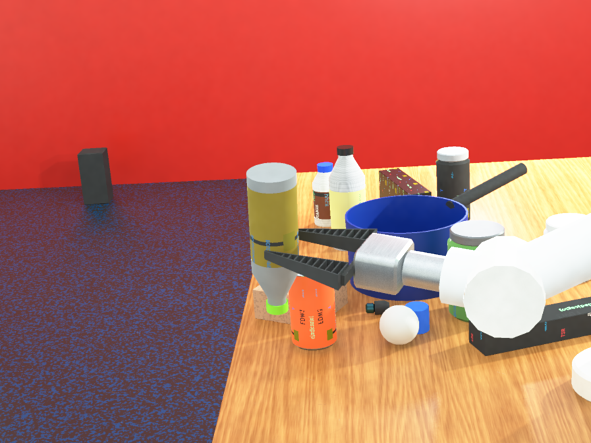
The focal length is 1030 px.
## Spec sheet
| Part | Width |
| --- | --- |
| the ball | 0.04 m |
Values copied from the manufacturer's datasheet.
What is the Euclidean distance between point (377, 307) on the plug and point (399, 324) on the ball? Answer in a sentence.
I get 0.09 m.
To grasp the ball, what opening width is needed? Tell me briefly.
0.04 m
